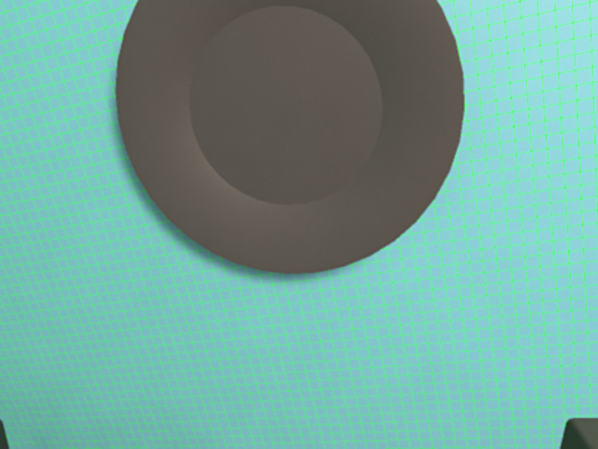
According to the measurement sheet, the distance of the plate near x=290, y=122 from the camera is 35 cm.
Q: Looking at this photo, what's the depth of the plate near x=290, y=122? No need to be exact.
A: 35 cm
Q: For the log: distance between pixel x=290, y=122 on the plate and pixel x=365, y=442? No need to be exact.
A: 27 cm
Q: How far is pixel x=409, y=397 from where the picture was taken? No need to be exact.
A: 42 cm
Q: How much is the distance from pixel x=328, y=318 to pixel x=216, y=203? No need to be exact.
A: 12 cm
